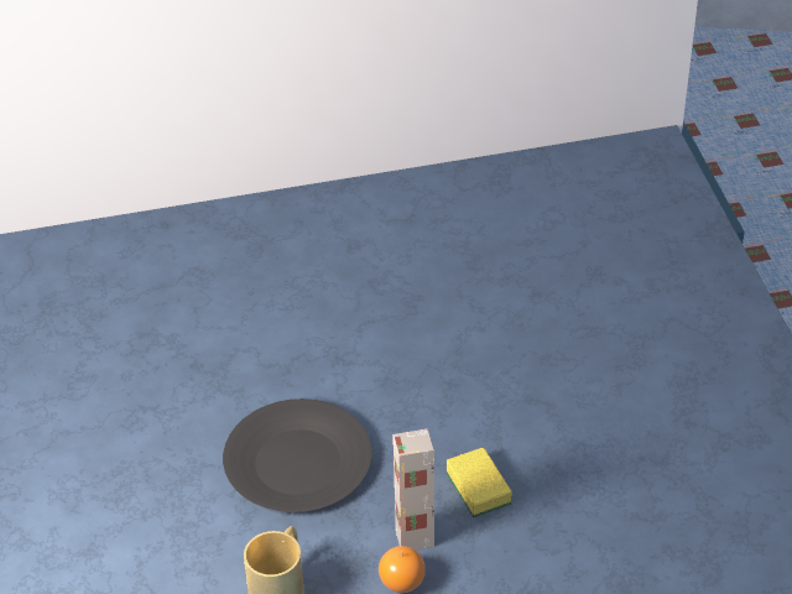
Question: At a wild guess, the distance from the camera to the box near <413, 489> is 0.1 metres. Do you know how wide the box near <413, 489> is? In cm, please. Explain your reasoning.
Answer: Distance ≈ 243.5 cm
Edges: (395, 488), (433, 488)
Size in the image = 433 - 395 = 38 px
Focal length ≈ 1780 px
Actual size = distance * size in the image / focal length = 243.5 * 38 / 1780 = 5.2 cm
